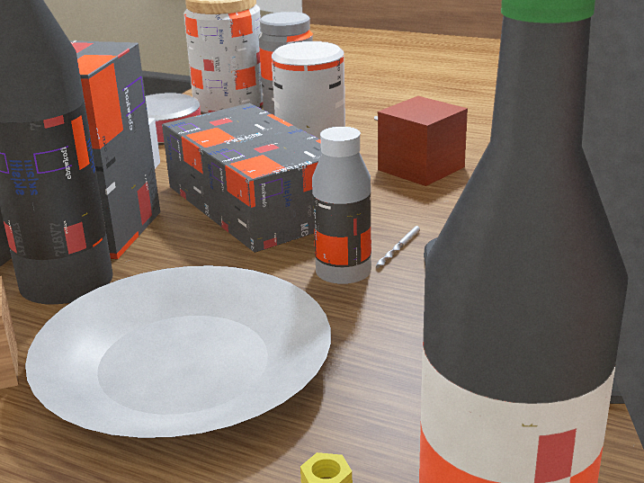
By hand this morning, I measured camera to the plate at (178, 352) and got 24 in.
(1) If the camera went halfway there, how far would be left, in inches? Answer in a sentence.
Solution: That would be 12 in.
